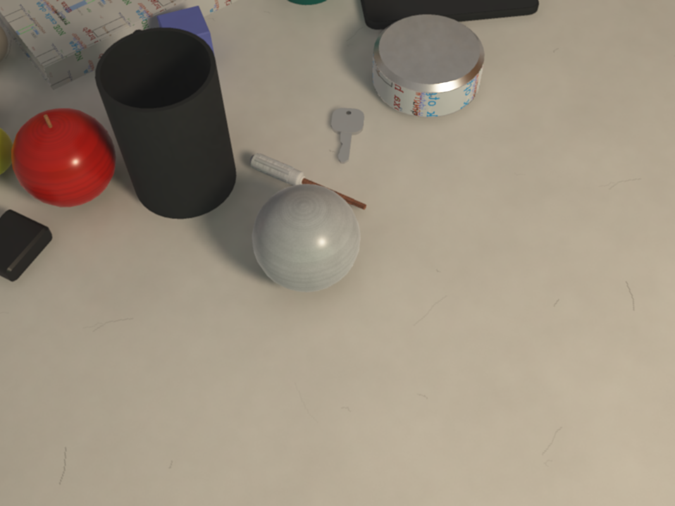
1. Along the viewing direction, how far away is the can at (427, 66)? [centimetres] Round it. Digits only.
60
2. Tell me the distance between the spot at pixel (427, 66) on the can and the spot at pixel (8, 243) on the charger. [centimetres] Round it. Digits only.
33
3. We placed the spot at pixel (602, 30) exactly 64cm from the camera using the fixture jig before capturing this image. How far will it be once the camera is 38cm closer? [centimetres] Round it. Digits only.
26
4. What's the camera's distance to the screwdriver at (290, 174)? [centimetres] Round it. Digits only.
55
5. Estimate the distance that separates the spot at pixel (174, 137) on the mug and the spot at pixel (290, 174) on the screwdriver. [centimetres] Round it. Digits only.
10
